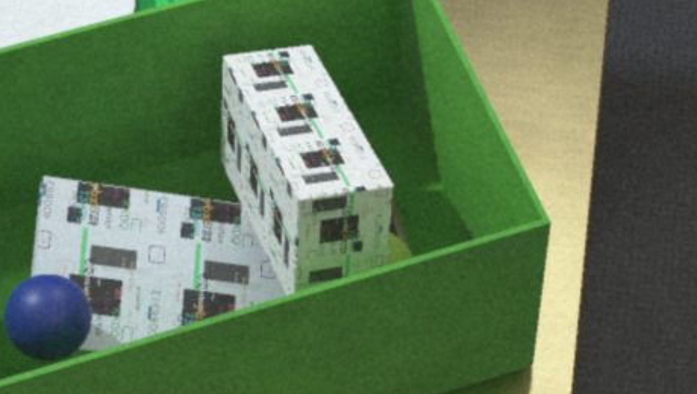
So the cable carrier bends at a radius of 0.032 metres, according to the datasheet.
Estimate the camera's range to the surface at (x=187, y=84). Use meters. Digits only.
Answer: 1.55
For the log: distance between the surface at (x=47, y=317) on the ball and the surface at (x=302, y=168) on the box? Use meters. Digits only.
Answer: 0.19
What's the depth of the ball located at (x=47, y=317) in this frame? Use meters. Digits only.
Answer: 1.37
